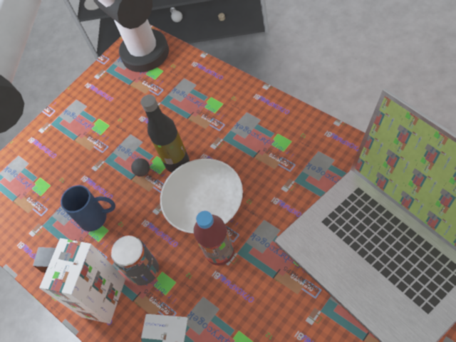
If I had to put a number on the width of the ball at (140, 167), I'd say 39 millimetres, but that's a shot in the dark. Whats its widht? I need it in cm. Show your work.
Depth ≈ 120.8 cm
Edge pixels: (131, 167), (149, 167)
Size in pixels = 149 - 131 = 18 px
Focal length ≈ 540 px
Physical size = depth · size in pixels / focal length = 120.8 · 18 / 540 = 4.0 cm
